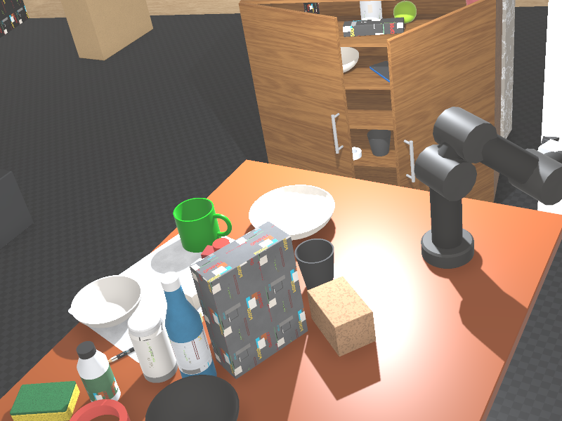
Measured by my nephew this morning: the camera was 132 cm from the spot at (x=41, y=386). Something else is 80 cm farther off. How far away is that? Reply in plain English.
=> Going by the figure you gave, it's 212 cm.
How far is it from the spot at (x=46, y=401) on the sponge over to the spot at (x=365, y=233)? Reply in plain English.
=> I get 71 cm.
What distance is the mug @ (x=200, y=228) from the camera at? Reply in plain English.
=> The camera is 159 cm from the mug @ (x=200, y=228).
